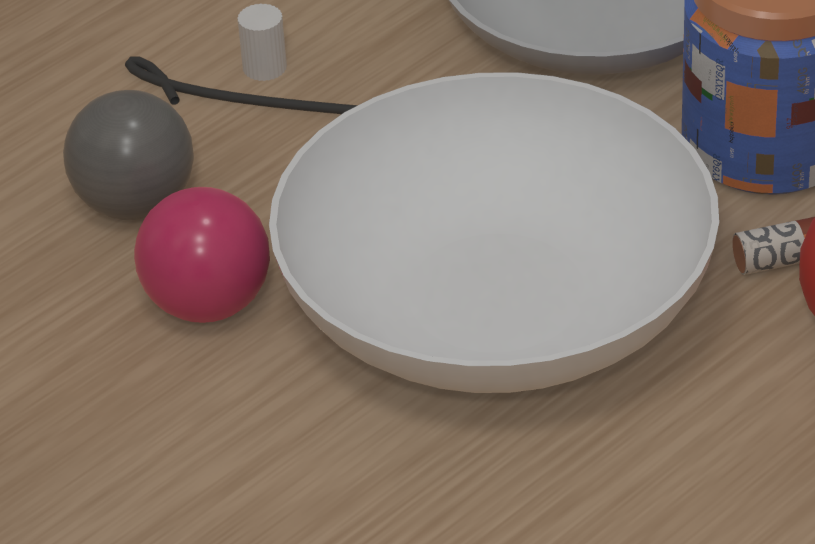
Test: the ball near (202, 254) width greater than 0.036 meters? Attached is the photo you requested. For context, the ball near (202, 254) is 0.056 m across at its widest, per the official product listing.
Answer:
yes
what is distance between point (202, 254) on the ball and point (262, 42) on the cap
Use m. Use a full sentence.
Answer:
The 3D distance between point (202, 254) on the ball and point (262, 42) on the cap comes to 0.178 meters.
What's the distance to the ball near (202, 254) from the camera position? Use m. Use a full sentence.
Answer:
The depth of the ball near (202, 254) is 1.205 meters.
